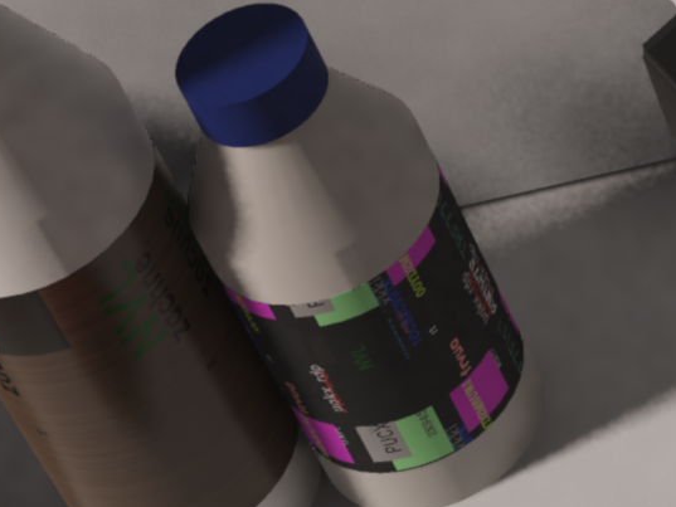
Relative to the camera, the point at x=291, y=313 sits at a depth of 87 cm.
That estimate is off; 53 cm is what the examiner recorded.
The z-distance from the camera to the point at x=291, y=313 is 53 cm.
